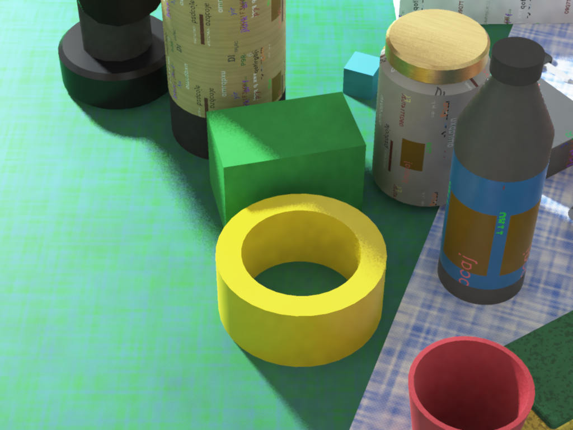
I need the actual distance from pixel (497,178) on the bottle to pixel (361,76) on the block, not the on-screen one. 0.247 m
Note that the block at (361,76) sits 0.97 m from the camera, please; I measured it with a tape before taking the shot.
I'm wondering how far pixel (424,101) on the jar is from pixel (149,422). 0.29 m
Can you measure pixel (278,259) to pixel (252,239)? 0.042 m
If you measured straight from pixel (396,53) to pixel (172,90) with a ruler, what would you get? 0.195 m
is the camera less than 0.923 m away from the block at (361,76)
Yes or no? No
